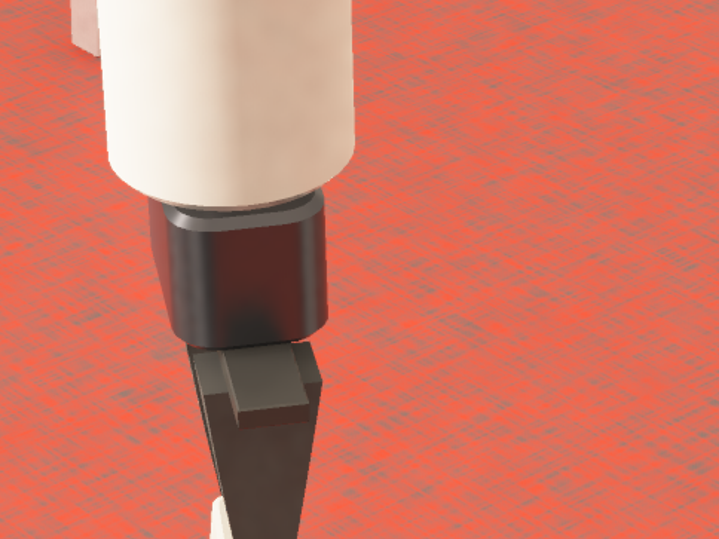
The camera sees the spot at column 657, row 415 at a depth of 2679 millimeters.
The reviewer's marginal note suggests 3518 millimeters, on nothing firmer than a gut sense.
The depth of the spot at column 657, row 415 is 2679 millimeters.
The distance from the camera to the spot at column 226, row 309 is 792 millimeters.
